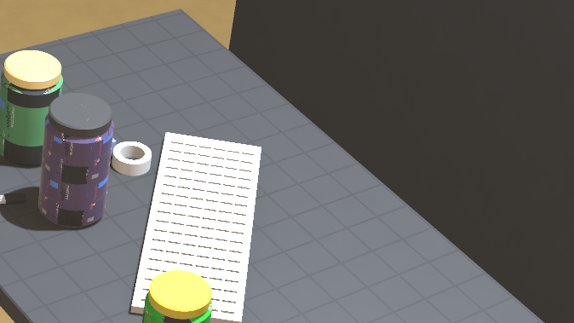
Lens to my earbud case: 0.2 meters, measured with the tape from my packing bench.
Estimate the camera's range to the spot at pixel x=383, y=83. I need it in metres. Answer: 2.4 meters
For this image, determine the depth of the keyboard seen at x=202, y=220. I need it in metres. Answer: 2.1 meters
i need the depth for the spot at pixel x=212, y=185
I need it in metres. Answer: 2.2 meters
